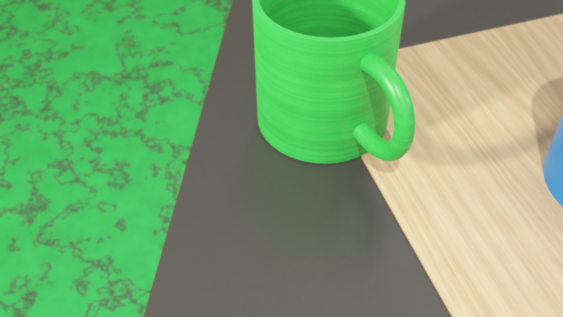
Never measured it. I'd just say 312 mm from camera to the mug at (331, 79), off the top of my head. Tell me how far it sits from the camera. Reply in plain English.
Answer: The distance between the lens and the mug at (331, 79) is 324 mm.
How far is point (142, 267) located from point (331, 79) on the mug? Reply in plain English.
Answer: The vector from point (331, 79) on the mug to point (142, 267) has a length of 1190 mm.
